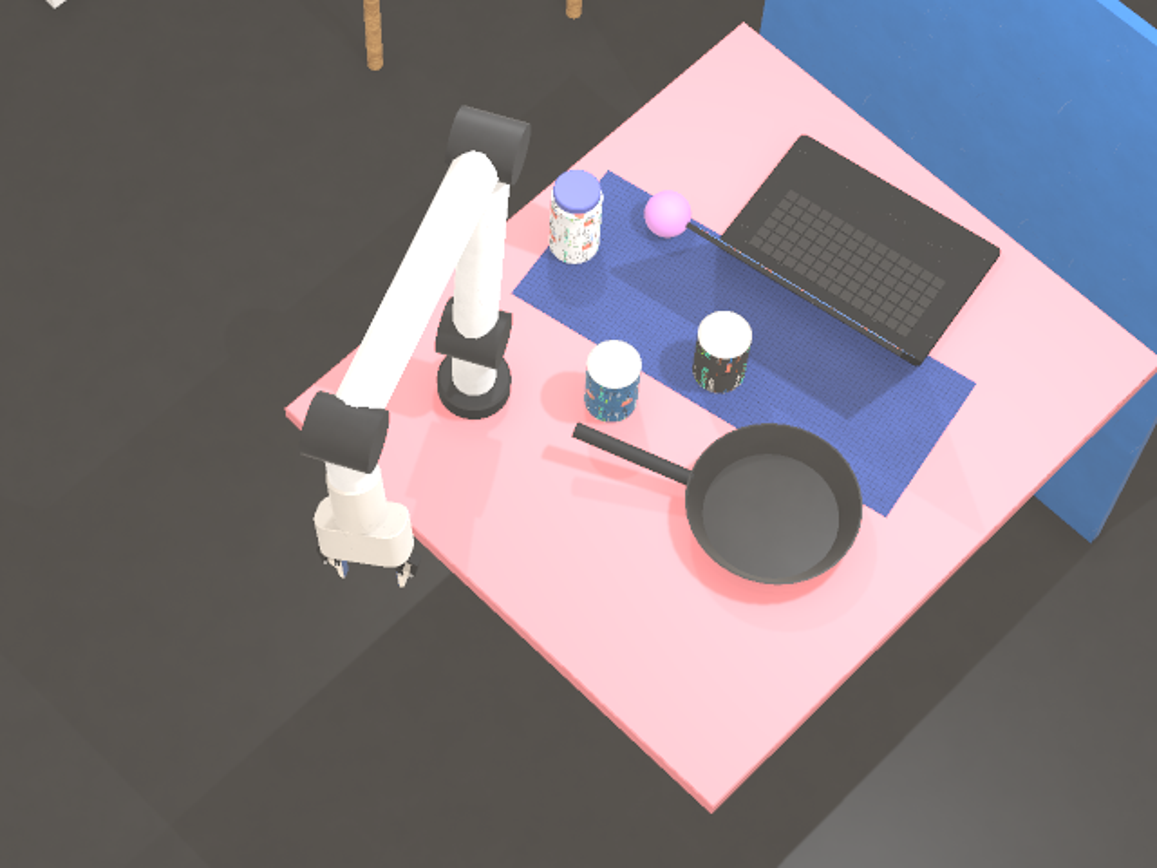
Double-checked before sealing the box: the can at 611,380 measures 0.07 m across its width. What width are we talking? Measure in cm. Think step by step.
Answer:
Actual size ≈ 7.0 cm (as stated)
There's nothing to calculate: the width is 7.0 cm.
